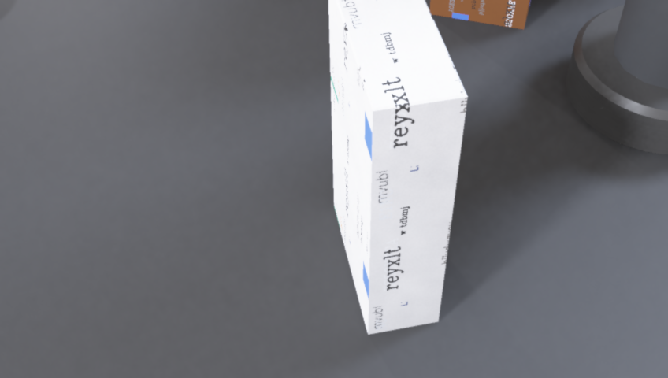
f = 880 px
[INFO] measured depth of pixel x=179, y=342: 45 centimetres
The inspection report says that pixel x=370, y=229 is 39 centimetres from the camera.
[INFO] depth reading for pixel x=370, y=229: 39 centimetres
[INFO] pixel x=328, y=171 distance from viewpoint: 53 centimetres
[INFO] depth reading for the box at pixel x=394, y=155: 36 centimetres
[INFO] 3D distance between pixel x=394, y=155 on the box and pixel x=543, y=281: 16 centimetres
